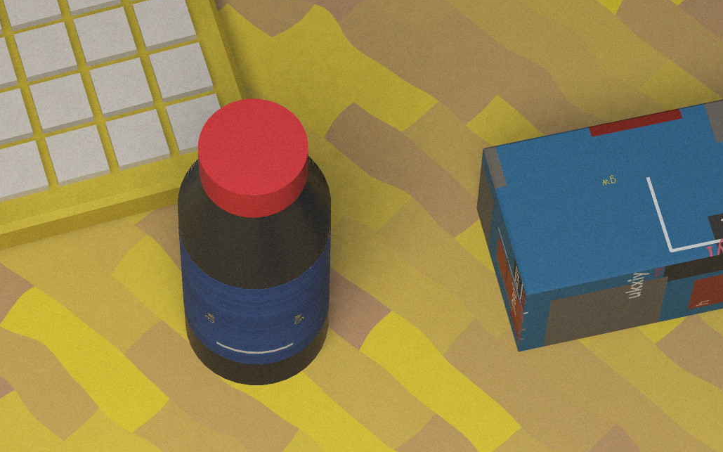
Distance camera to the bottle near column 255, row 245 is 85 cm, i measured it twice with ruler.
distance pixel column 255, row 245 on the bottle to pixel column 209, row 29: 12.4 cm
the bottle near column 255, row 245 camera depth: 85 cm
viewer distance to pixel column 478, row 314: 93 cm
